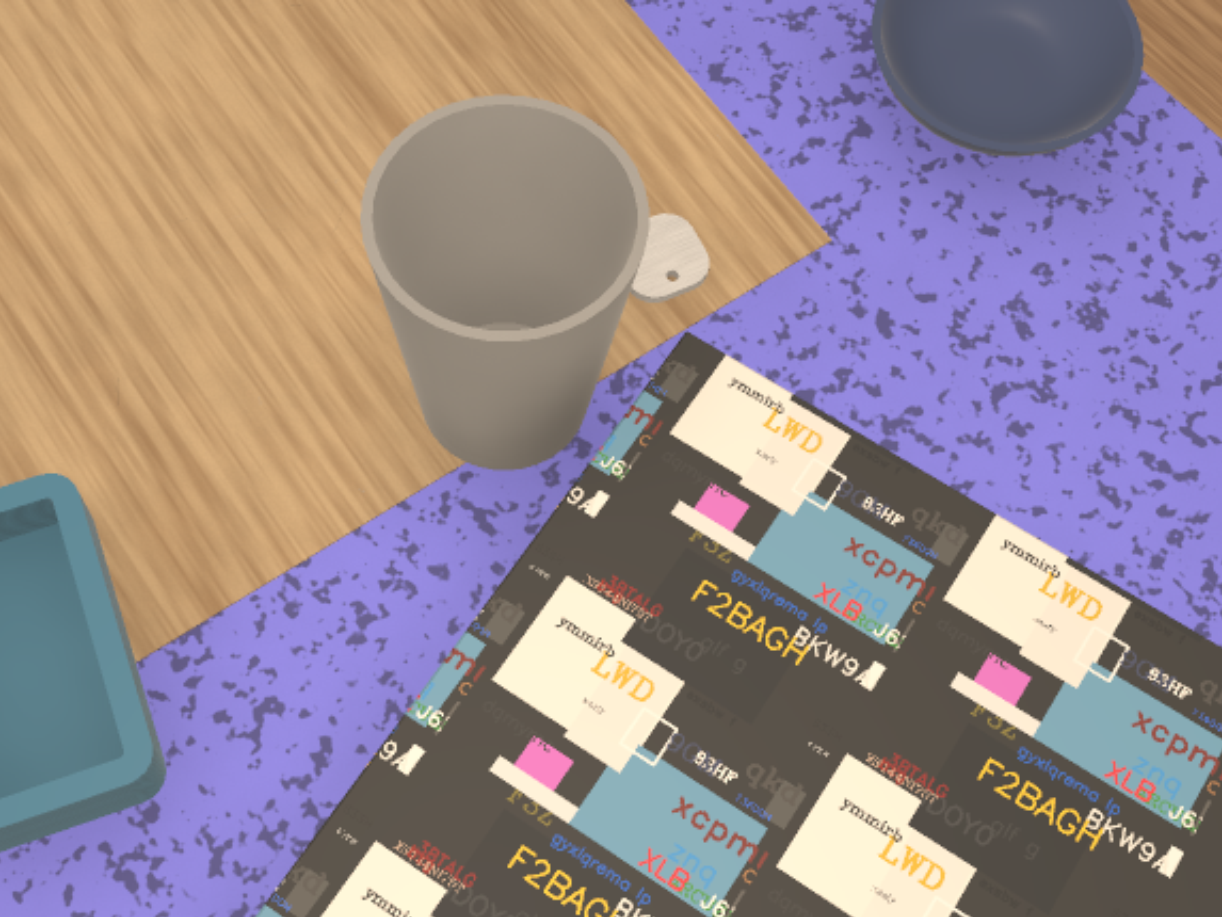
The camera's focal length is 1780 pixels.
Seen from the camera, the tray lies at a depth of 0.501 metres.
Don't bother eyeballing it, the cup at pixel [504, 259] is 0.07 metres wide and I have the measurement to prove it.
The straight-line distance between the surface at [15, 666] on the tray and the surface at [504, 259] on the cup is 0.185 metres.
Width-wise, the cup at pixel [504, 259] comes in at 0.07 metres.
